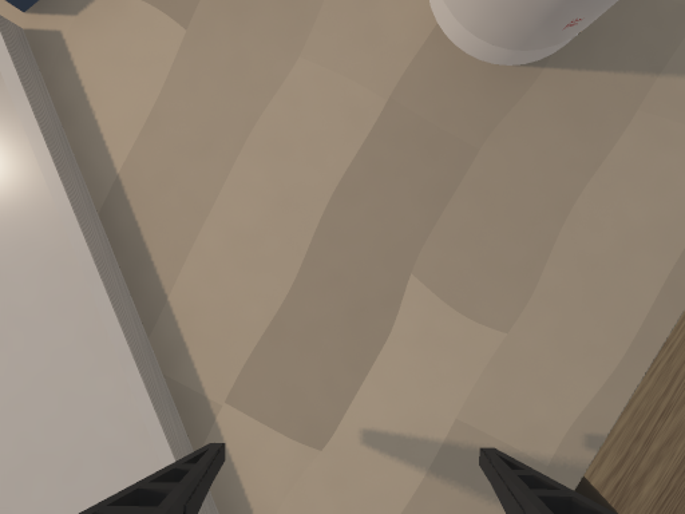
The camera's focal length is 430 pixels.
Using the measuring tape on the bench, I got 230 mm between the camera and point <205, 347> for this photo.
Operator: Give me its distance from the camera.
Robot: 230 mm
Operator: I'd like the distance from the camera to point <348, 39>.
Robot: 217 mm
